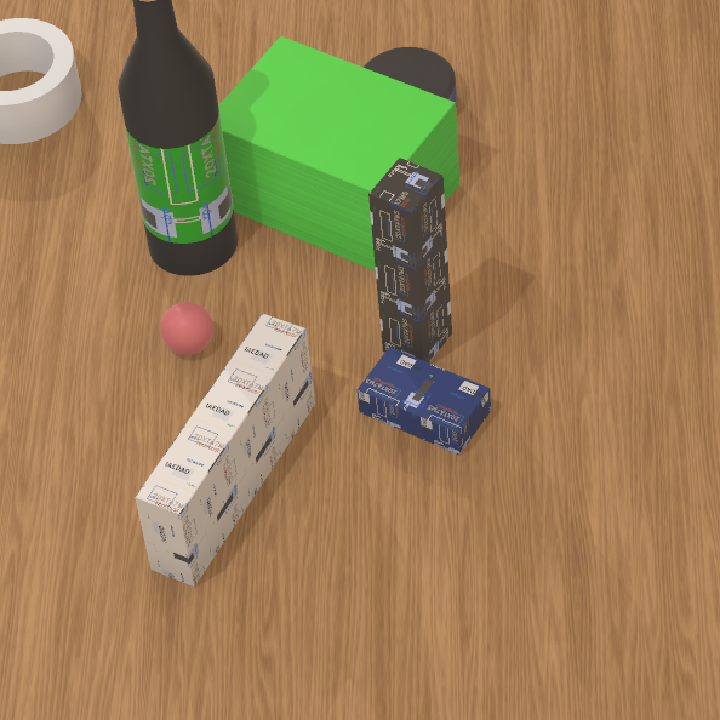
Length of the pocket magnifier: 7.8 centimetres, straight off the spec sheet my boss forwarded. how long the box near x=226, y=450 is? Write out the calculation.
Distance from the camera ≈ 191.1 cm
Edge pixels: (150, 563), (306, 330)
Apparent size = sqrt((306 - 150)^2 + (563 - 330)^2) = 280 px
Focal length ≈ 2530 px
Real size = distance from the camera * apparent size / focal length = 191.1 * 280 / 2530 = 21.1 cm
